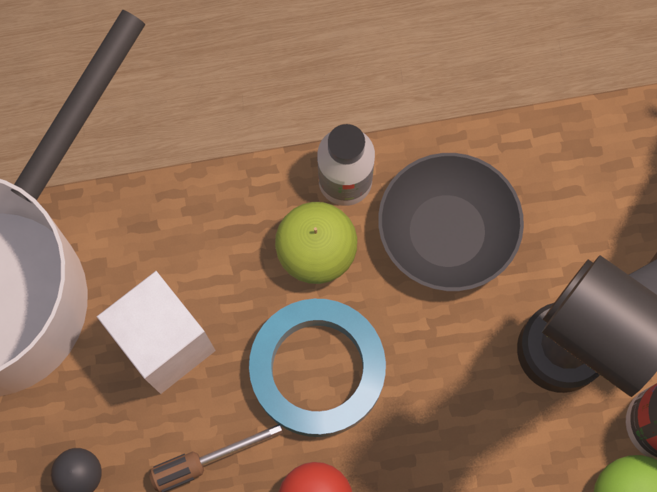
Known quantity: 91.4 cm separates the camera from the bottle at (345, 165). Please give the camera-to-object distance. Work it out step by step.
Depth: about 91.4 cm, as given
No estimate is needed, so the answer is 91.4 cm.
